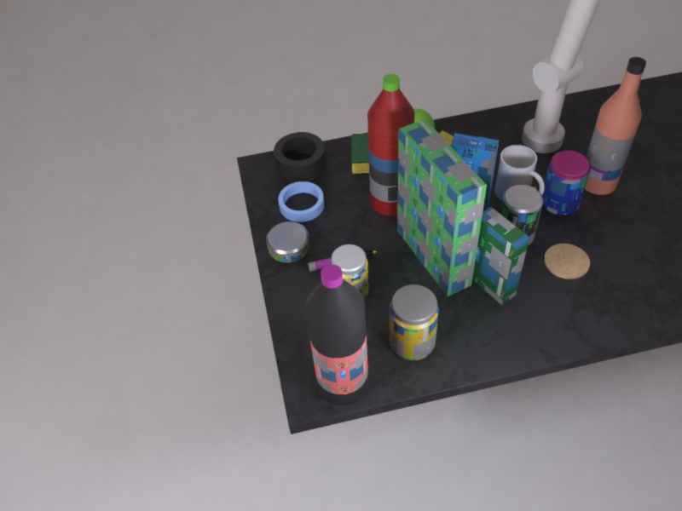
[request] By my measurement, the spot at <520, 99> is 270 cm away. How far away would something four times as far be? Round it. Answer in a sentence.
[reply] That comes to 1080 cm.
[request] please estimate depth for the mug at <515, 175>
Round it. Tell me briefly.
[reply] Depth: 140 cm.
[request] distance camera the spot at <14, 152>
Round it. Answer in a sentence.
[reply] The depth is 266 cm.
